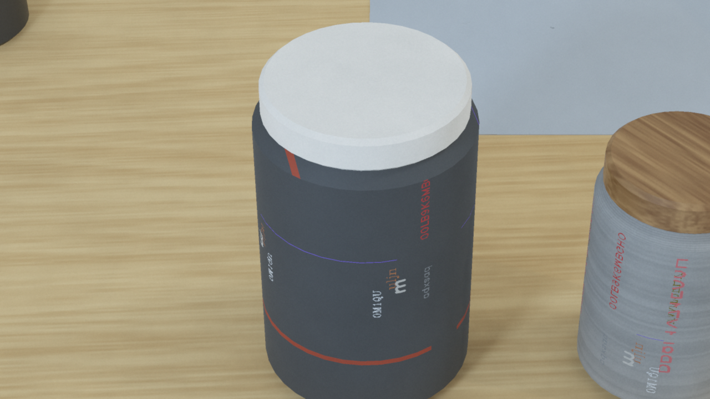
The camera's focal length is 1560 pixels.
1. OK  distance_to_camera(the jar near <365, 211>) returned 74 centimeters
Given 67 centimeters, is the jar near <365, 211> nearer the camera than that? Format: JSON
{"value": false}
